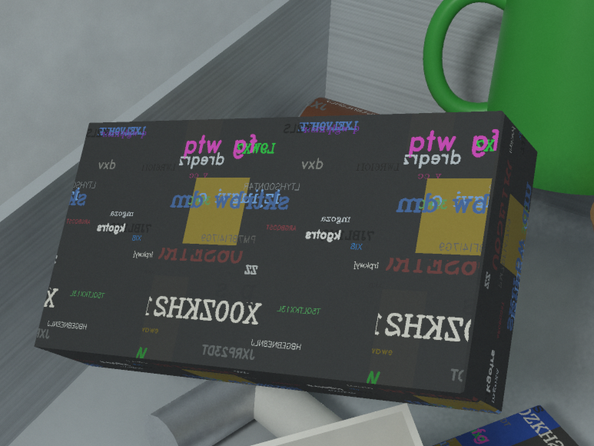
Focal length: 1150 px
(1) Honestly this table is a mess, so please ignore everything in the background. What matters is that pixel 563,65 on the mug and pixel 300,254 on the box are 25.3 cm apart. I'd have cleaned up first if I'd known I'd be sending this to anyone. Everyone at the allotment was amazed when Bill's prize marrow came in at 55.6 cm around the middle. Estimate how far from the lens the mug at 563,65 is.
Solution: Around 63.9 cm.
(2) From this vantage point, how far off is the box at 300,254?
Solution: Around 45.9 cm.
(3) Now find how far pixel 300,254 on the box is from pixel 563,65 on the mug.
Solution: 25.3 cm.
